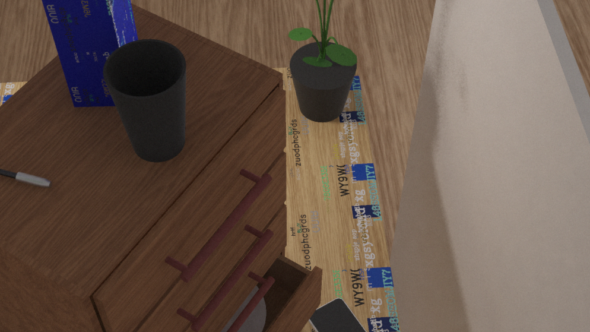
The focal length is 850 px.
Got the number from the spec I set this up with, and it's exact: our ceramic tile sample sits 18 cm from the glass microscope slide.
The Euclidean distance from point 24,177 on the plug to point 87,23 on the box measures 17.4 cm.
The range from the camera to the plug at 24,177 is 87.9 cm.
